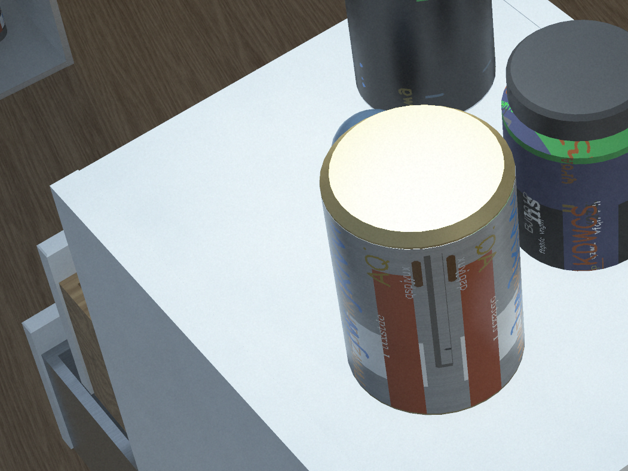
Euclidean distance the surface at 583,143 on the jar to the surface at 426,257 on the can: 10cm
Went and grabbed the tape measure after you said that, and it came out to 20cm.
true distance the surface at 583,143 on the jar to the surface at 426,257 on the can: 20cm
